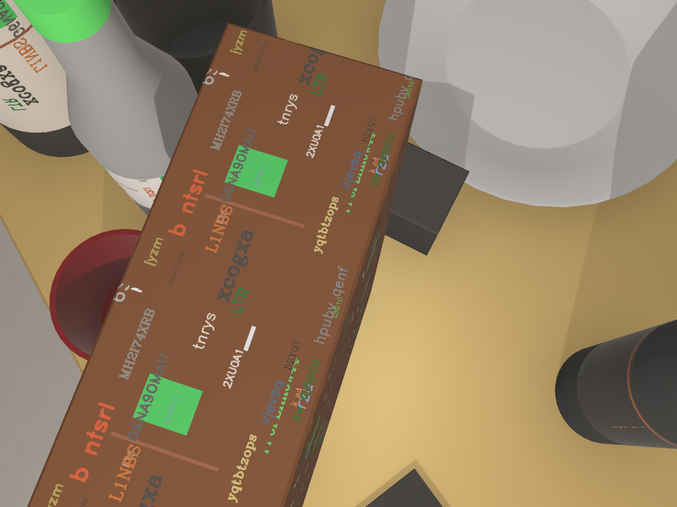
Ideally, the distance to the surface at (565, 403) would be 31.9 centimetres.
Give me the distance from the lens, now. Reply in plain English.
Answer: The camera depth at the surface at (565, 403) is 40.5 centimetres.
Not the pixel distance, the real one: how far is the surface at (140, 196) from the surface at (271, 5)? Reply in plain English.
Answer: The 3D distance between the surface at (140, 196) and the surface at (271, 5) comes to 13.6 centimetres.
